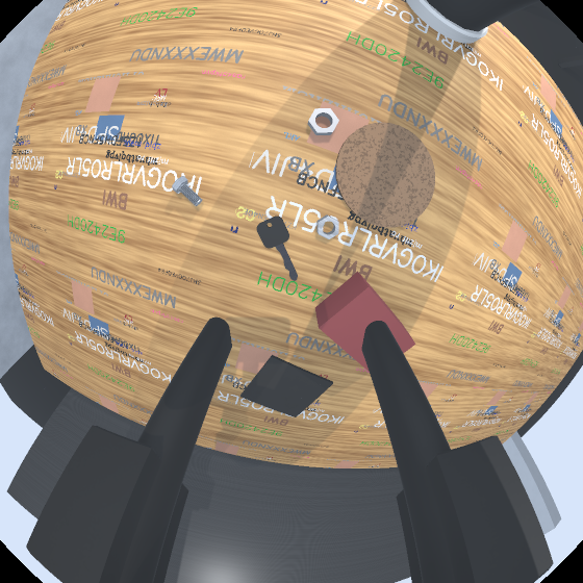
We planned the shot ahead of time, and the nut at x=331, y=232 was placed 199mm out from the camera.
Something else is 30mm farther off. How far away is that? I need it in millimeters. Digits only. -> 229
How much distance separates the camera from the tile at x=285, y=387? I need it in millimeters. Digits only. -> 283
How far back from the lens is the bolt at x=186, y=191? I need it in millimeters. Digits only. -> 177
